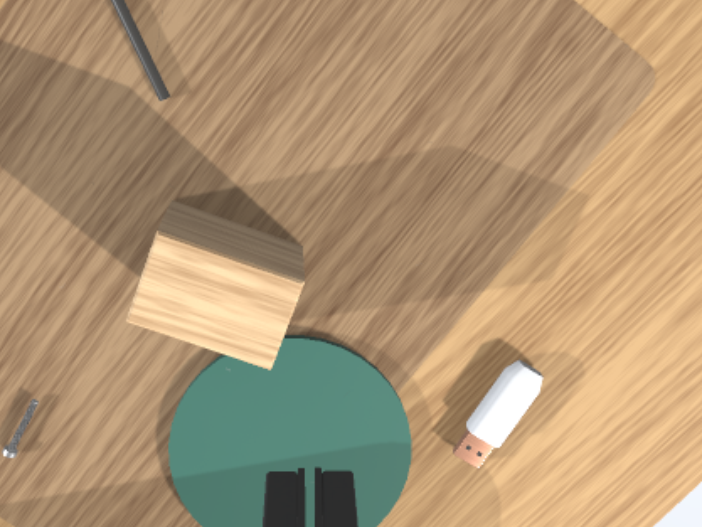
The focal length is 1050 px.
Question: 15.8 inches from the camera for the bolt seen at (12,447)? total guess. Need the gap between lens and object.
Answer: 16.2 inches

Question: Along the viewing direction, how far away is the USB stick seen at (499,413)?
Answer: 16.3 inches

